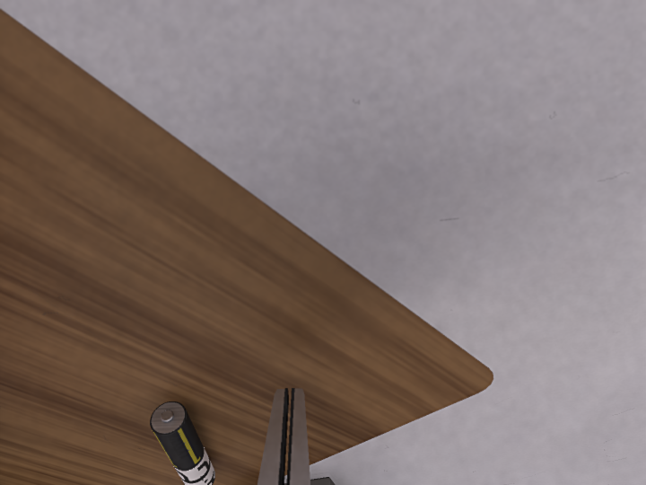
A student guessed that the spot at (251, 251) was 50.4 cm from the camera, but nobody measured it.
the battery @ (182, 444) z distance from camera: 15 cm.
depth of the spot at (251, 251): 10.9 cm.
